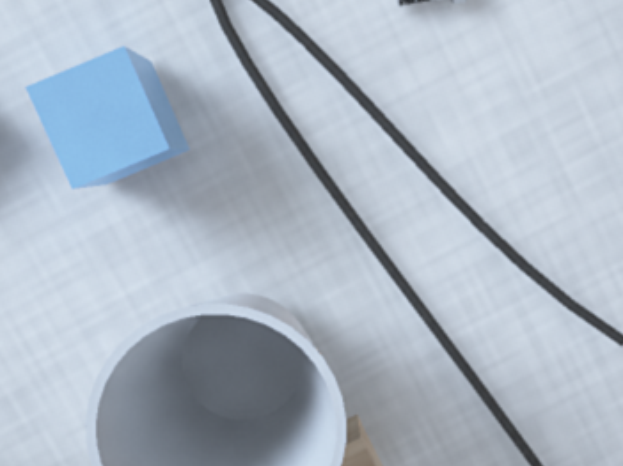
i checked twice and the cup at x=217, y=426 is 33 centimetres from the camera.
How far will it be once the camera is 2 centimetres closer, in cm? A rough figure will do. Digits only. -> 31
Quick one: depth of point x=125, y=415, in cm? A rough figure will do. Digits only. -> 28
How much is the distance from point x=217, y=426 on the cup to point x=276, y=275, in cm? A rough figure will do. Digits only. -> 6
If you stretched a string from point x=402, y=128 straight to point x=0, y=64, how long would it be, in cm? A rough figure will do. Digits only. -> 16
